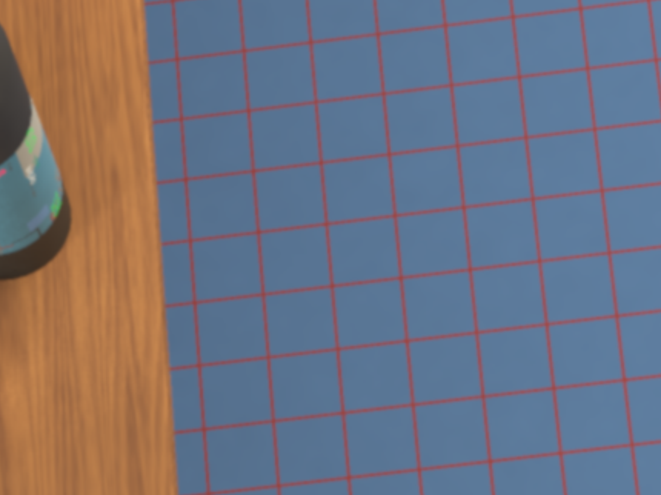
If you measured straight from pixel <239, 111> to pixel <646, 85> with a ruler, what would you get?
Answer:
about 0.35 meters
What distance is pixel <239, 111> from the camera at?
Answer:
about 3.87 meters
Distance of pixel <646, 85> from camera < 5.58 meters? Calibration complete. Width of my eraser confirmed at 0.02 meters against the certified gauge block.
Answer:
yes
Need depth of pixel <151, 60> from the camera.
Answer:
about 3.91 meters
